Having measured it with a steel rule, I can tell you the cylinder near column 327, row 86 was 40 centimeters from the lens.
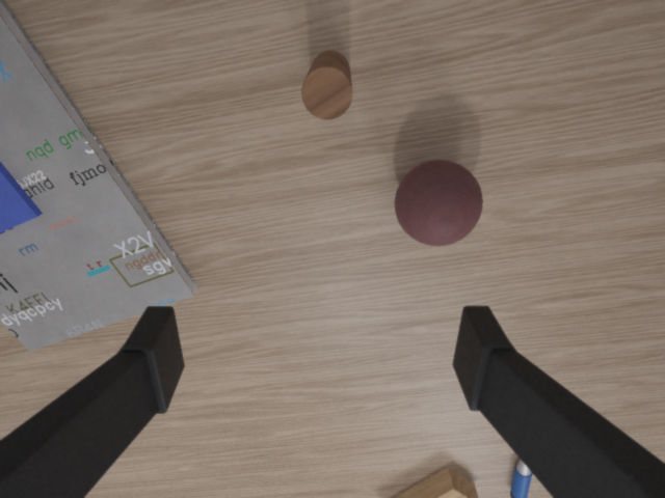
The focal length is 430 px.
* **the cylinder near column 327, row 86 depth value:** 40 centimeters.
